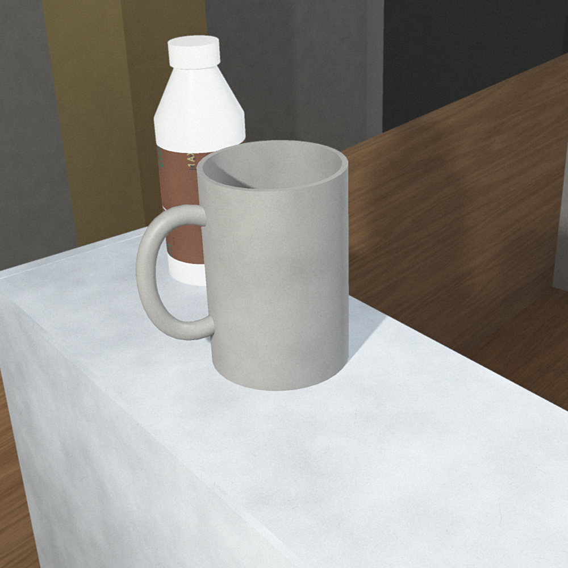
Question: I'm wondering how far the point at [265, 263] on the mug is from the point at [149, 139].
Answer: Around 1411 millimetres, point to point.

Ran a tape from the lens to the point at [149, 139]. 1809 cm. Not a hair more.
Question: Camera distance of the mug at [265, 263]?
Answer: Close to 447 millimetres.

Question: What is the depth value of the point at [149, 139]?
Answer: 1809 cm can't be right. It looks like about 1809 millimetres.

